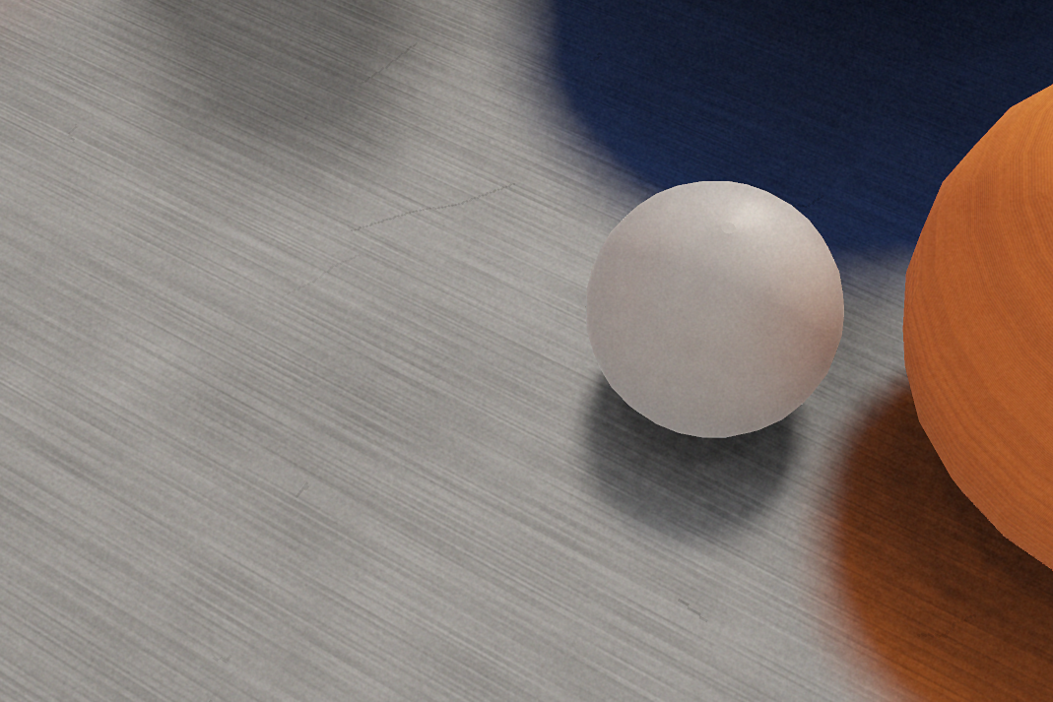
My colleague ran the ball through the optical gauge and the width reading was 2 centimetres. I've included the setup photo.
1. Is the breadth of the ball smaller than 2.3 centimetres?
yes
